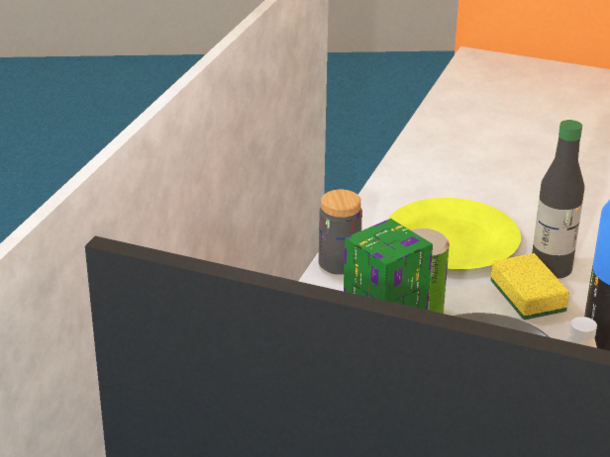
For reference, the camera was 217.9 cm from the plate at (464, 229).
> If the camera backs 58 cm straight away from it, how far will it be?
That comes to 275.9 cm.
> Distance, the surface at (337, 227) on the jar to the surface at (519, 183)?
It comes to 46.9 cm.
